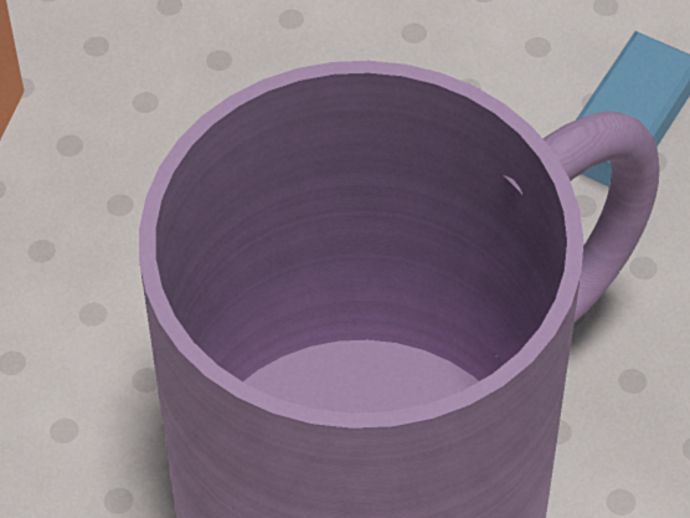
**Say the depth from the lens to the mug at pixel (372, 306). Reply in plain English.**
51 centimetres, roughly.

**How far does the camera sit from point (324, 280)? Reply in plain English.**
About 50 centimetres.

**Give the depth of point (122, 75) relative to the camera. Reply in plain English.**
The camera is 57 centimetres from point (122, 75).

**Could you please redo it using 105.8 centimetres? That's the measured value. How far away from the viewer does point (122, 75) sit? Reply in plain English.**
That's given as 105.8 centimetres.

